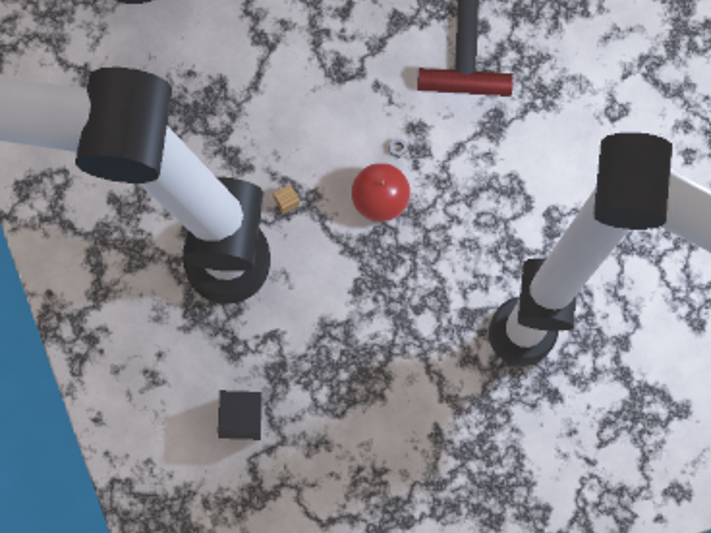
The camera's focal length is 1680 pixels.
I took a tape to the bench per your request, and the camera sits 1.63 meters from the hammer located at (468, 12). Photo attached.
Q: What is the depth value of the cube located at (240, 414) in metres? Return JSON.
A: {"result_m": 1.5}
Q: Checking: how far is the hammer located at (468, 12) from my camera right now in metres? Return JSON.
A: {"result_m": 1.63}
